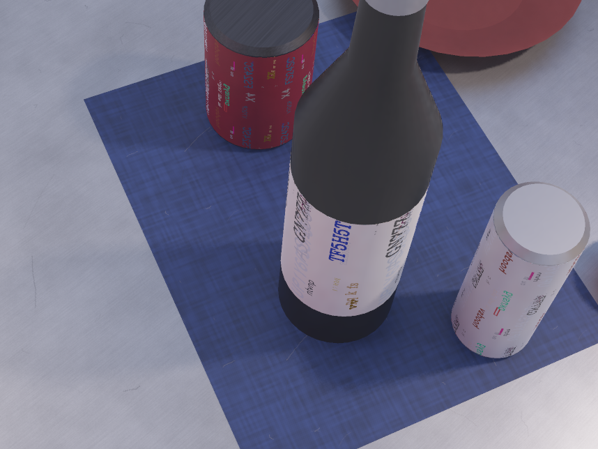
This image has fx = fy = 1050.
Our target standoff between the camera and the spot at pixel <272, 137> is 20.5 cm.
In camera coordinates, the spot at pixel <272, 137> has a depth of 73.1 cm.
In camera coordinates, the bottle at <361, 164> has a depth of 50.7 cm.
